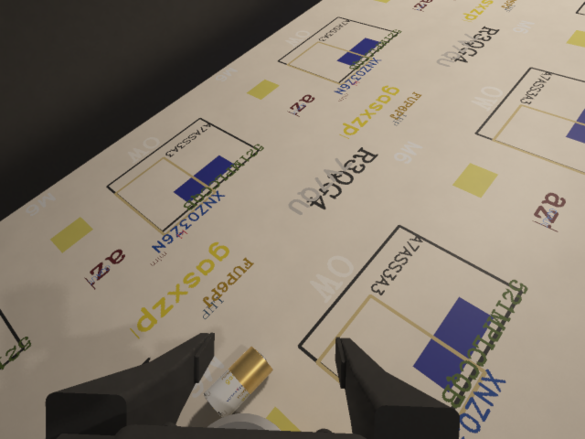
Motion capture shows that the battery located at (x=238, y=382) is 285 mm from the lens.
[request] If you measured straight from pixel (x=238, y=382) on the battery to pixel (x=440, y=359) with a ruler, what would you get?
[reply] 159 mm.
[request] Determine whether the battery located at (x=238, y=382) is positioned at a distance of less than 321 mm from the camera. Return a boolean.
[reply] True
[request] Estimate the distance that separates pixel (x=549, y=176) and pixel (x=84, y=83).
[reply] 587 mm.
